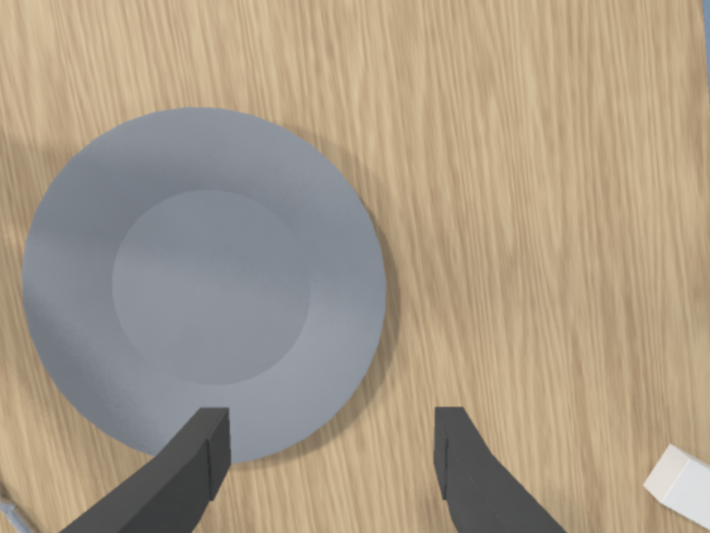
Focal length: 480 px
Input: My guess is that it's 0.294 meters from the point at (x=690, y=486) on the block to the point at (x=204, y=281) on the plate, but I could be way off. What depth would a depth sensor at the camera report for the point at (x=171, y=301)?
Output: Around 0.279 meters.
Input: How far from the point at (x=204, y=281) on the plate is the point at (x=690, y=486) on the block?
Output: Around 0.302 meters.
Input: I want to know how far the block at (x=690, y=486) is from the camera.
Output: Around 0.268 meters.
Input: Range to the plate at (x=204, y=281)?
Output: Around 0.277 meters.
